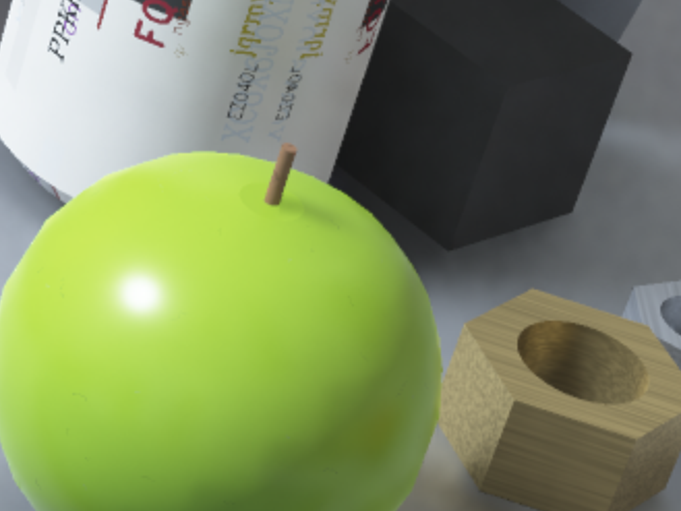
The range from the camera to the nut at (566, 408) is 60.2 centimeters.
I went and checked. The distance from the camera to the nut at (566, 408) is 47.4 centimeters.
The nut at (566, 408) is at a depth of 47.4 centimeters.
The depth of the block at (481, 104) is 52.1 centimeters.
